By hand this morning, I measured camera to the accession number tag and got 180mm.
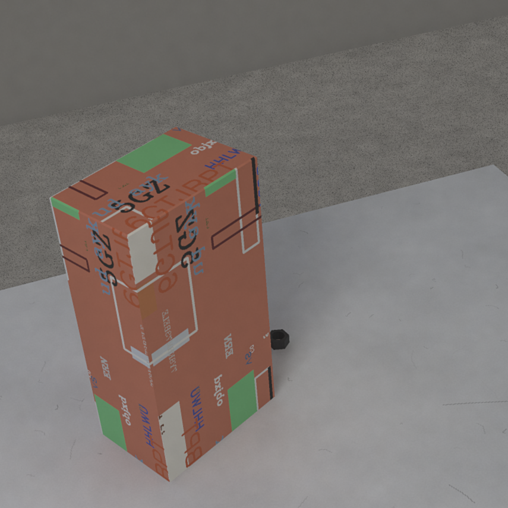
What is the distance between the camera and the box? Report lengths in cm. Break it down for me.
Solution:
Real size ≈ 10.9 cm
Edges: (77, 325), (265, 283)
Size in the image = √((265 − 77)² + (325 − 283)²) = 193 px
Focal length ≈ 960 px
Depth = focal length × real size ÷ size in the image = 960 × 10.9 ÷ 193 = 54.2 cm
